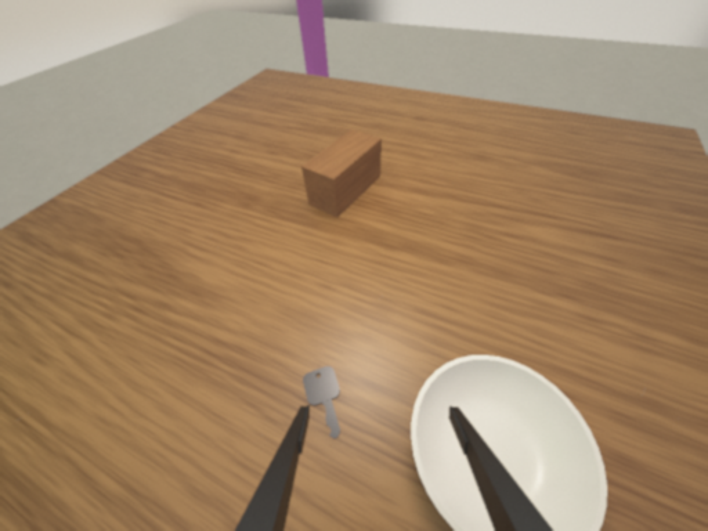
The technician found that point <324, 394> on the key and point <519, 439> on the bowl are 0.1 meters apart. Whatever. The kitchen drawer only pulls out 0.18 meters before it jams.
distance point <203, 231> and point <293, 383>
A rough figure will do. 0.16 meters
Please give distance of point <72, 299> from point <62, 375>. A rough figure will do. 0.06 meters
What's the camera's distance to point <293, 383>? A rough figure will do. 0.17 meters
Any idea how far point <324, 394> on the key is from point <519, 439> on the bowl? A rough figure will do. 0.1 meters
